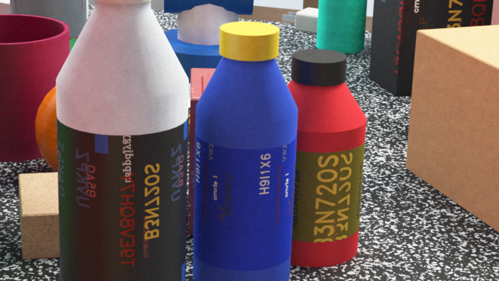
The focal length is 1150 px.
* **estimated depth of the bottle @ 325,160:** 62 cm
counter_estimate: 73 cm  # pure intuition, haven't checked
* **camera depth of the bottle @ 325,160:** 62 cm
